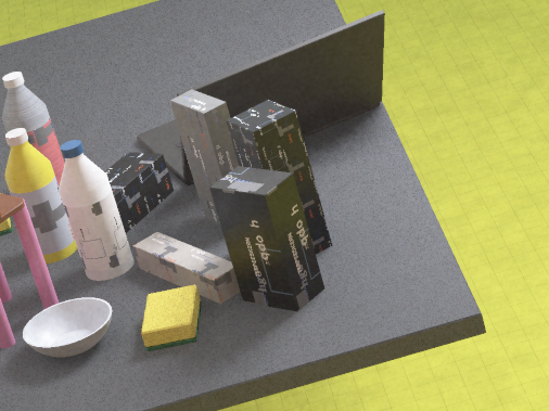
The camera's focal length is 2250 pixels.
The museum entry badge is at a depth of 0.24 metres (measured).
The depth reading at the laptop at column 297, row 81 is 3.27 metres.
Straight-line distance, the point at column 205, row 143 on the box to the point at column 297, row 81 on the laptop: 0.23 metres.
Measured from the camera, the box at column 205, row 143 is 3.11 metres away.
